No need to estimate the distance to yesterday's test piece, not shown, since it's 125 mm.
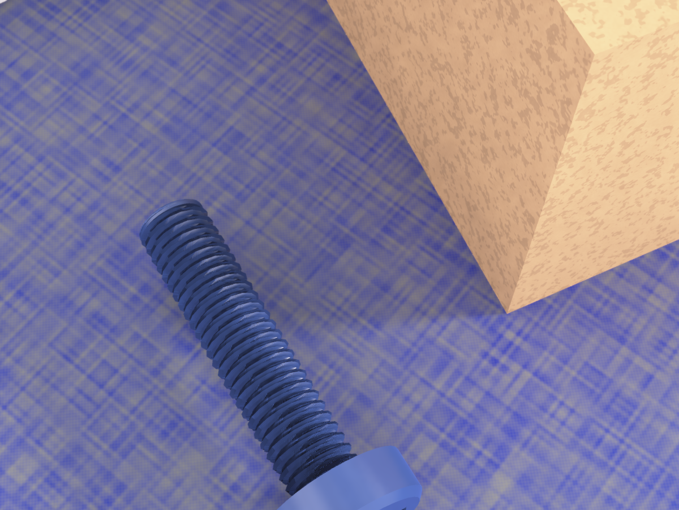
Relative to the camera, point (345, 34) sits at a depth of 367 mm.
